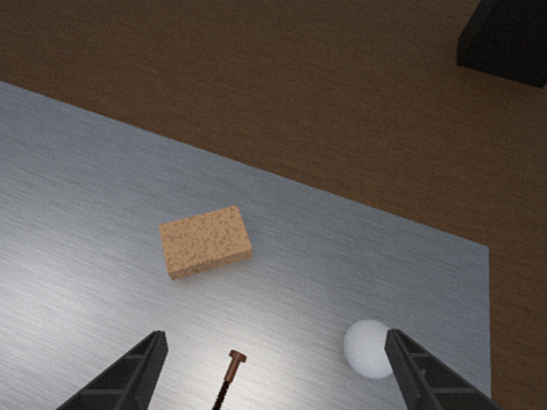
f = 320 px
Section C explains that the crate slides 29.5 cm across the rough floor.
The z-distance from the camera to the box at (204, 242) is 44.6 cm.
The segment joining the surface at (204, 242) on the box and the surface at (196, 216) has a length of 4.3 cm.
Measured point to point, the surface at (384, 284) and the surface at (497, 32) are 248.7 cm apart.
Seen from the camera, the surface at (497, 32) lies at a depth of 214.2 cm.
